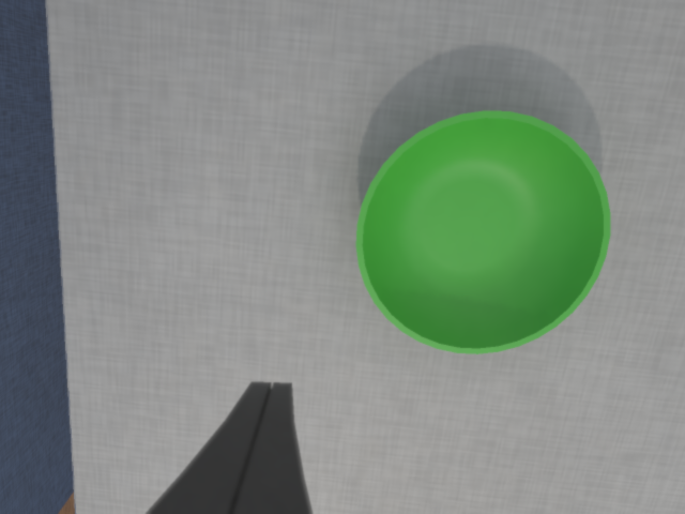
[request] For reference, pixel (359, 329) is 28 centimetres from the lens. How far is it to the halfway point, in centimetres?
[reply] 14 centimetres.
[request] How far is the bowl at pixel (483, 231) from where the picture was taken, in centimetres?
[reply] About 25.9 centimetres.
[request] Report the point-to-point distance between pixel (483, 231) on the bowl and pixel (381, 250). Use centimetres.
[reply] About 5.4 centimetres.
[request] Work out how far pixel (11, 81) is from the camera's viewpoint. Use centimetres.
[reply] About 65.8 centimetres.
